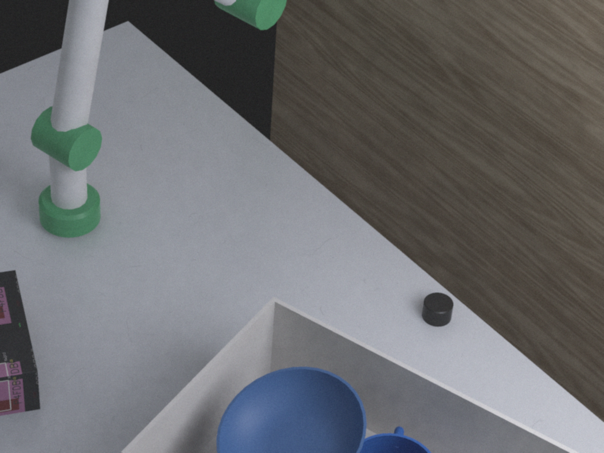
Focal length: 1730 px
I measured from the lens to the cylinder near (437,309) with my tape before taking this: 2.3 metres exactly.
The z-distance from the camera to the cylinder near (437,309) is 2.3 metres.
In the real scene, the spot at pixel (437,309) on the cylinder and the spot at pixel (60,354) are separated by 0.5 metres, point to point.
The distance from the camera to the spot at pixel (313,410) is 2.04 metres.
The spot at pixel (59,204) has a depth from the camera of 2.38 metres.
